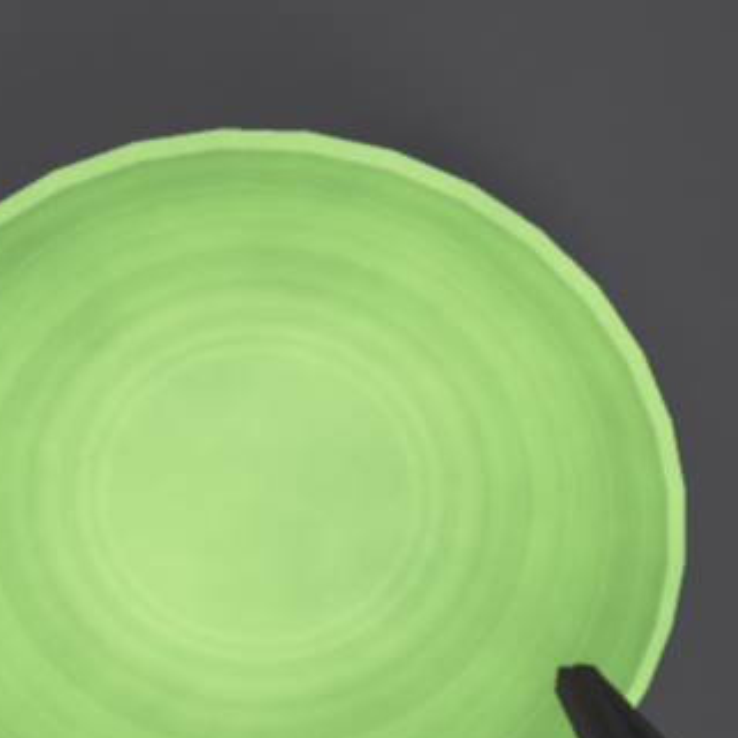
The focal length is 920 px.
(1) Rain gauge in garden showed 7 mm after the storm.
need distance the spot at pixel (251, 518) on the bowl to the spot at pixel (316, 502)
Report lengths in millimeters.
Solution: 17 mm
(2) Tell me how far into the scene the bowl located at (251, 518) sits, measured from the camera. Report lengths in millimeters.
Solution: 229 mm
